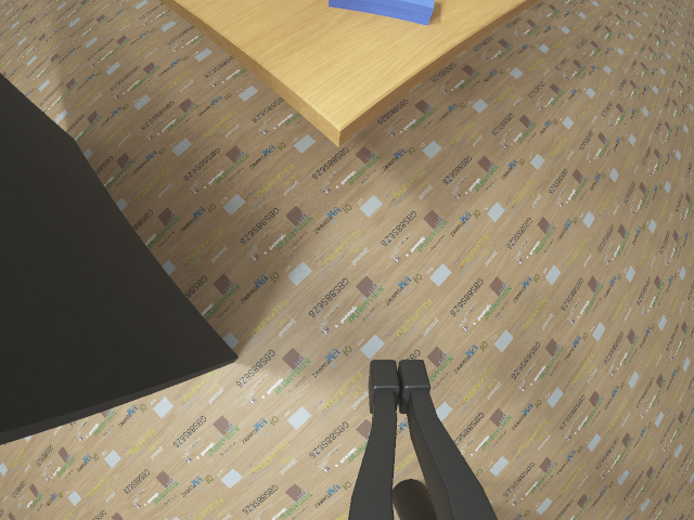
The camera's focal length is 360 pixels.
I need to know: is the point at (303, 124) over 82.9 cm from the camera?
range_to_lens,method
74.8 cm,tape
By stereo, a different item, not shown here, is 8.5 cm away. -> no
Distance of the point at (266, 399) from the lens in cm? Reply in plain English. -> The z-distance from the camera to the point at (266, 399) is 64 cm.
